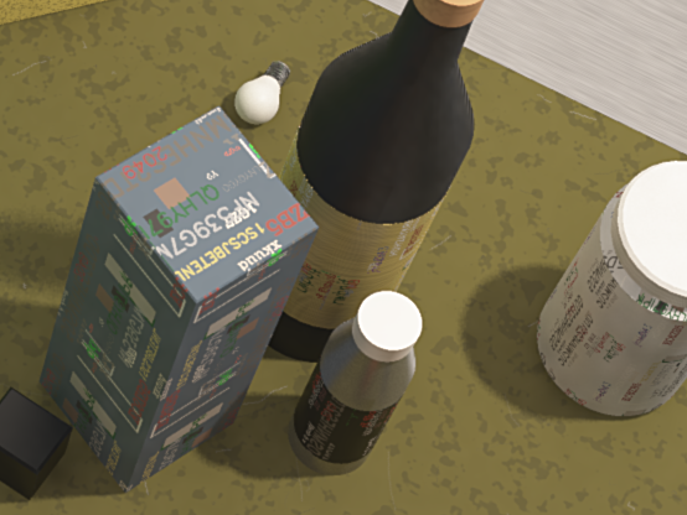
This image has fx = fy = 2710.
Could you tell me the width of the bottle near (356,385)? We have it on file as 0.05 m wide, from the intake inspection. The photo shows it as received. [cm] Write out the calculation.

Actual size = 5.0 cm, as given
There's nothing to calculate: the width is 5.0 cm.
